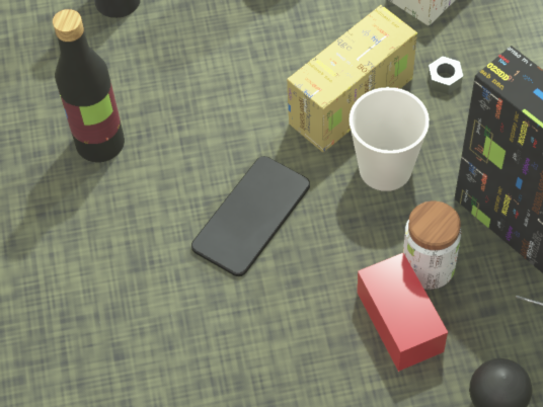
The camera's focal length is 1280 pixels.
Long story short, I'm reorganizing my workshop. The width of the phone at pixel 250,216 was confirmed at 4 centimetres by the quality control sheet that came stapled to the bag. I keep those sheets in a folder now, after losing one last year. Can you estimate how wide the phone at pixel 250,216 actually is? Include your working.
Real size ~ 4.0 cm (as stated)
There's nothing to calculate: the width is 4.0 cm.
